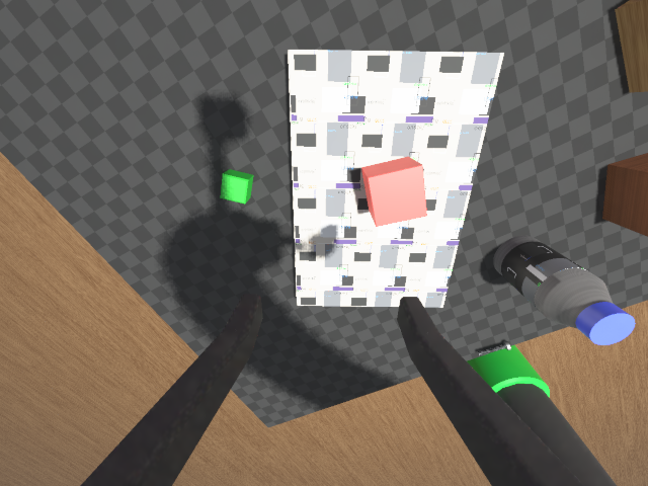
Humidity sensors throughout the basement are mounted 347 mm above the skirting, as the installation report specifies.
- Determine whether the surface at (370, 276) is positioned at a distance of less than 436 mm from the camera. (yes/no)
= Yes
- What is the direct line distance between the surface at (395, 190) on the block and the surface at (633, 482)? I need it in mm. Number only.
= 2622
